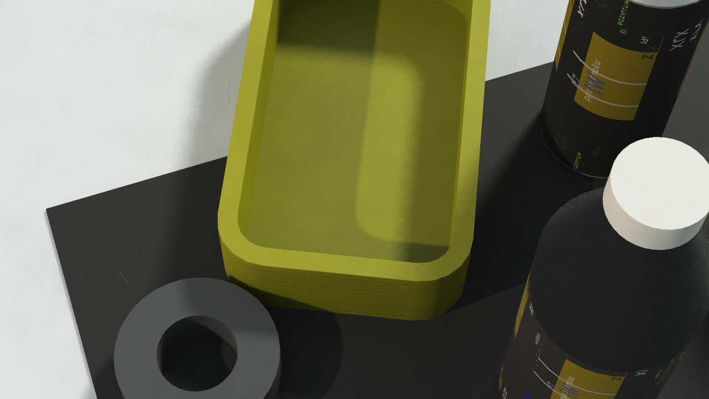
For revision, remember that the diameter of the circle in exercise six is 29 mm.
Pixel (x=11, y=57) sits 631 mm from the camera.
